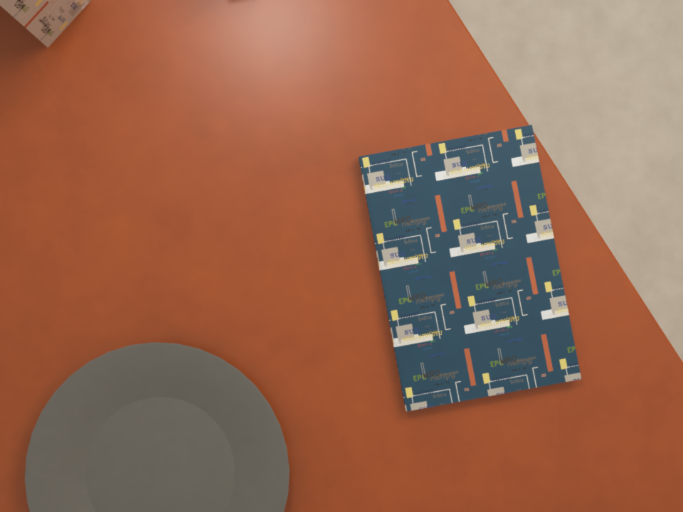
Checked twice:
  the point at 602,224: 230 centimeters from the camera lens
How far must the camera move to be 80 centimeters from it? 150 centimeters
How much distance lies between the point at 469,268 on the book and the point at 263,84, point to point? 33.6 centimeters
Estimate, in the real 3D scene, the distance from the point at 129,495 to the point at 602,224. 133.4 centimeters
